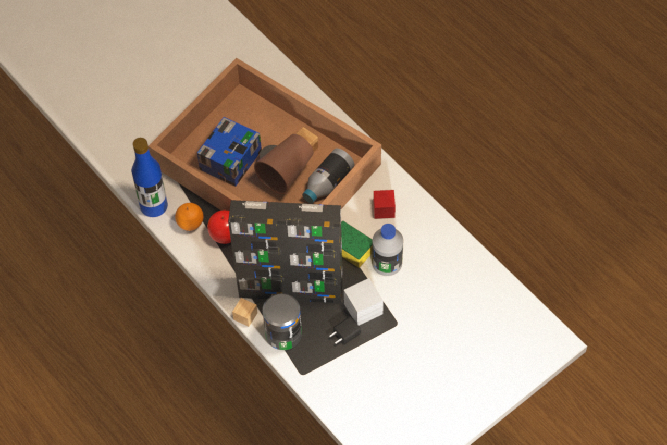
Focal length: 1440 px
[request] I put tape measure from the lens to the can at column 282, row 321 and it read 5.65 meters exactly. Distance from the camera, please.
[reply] 5.65 meters.
